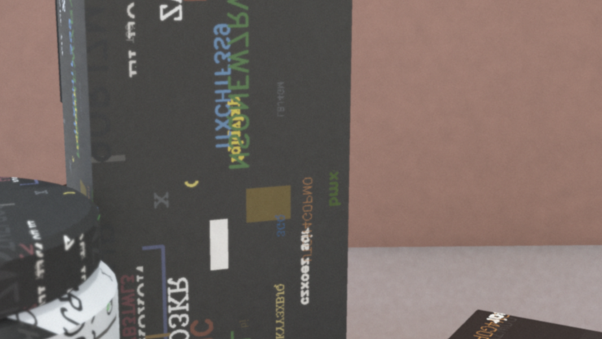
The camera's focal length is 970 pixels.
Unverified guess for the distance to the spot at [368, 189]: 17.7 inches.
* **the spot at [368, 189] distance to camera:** 108.7 inches
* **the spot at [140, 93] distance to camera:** 10 inches
